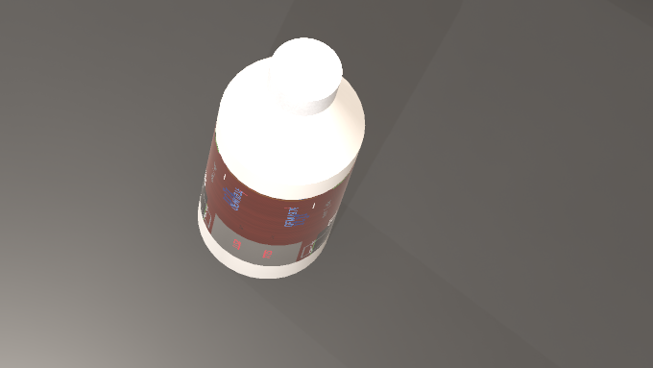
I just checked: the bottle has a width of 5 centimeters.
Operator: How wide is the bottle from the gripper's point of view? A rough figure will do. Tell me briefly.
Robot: From what you told me, 5 centimeters.
